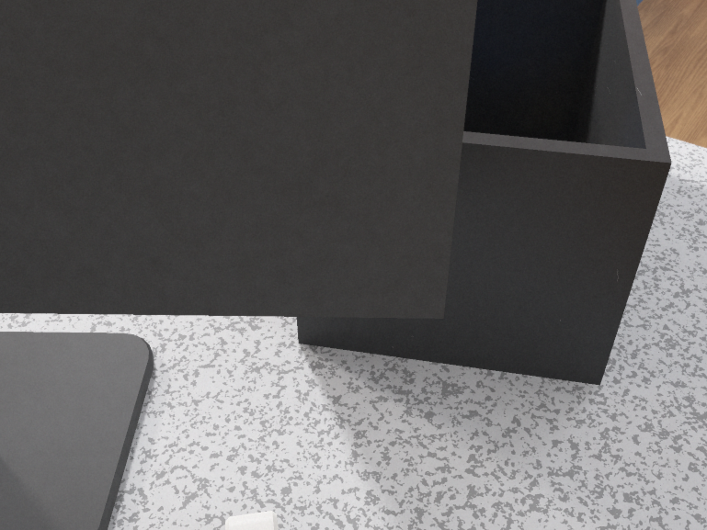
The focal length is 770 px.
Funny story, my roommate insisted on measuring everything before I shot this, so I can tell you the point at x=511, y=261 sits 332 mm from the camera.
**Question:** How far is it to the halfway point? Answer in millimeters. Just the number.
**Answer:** 166

